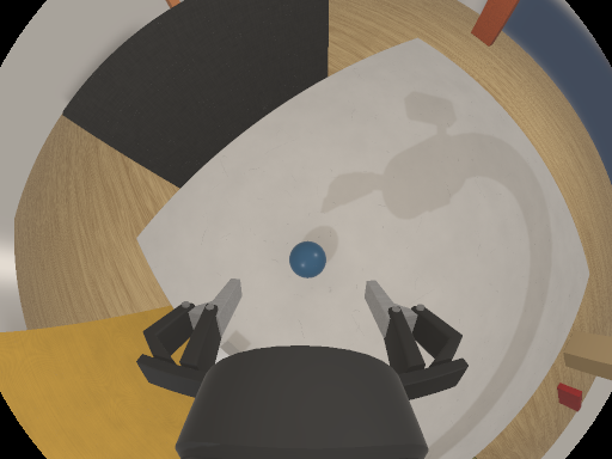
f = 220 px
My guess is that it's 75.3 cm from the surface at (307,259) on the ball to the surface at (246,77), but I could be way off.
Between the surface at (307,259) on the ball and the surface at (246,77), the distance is 58.3 cm.
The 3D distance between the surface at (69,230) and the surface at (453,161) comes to 246.1 cm.
